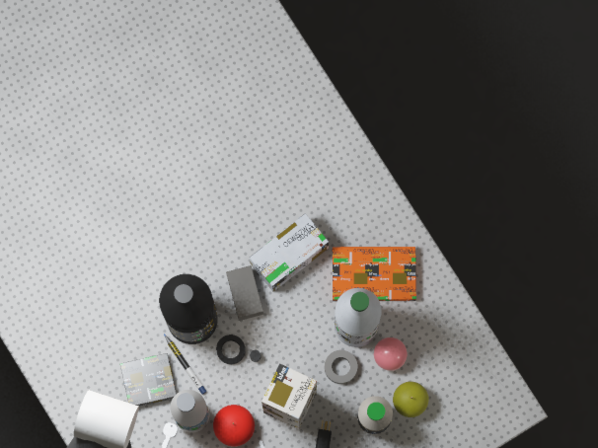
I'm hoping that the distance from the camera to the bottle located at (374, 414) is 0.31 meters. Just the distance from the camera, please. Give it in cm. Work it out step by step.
Real size ≈ 5.6 cm
Edge pixels: (358, 410), (390, 420)
Size in the image = √((390 − 358)² + (420 − 410)²) = 34 px
Focal length ≈ 2490 px
Depth = focal length × real size ÷ size in the image = 2490 × 5.6 ÷ 34 = 410.1 cm
